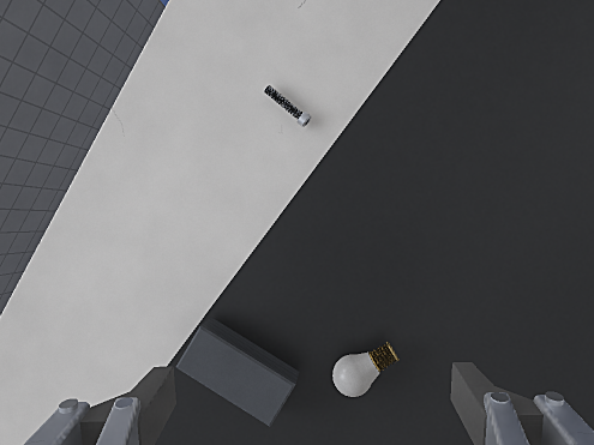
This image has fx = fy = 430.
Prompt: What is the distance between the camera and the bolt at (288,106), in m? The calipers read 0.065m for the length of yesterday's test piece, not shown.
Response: Close to 0.279m.

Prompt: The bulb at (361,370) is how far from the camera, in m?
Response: 0.259m.

